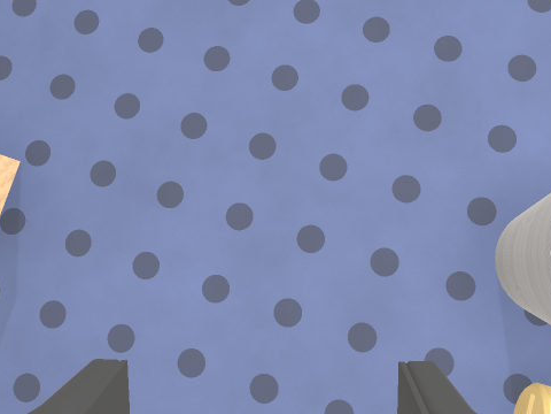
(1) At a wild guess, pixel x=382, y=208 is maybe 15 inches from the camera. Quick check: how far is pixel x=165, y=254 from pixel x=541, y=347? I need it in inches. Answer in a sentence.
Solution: From pixel x=165, y=254 to pixel x=541, y=347 it is 8 inches.
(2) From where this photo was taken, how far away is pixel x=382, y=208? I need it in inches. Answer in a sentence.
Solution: The depth at pixel x=382, y=208 is 11 inches.
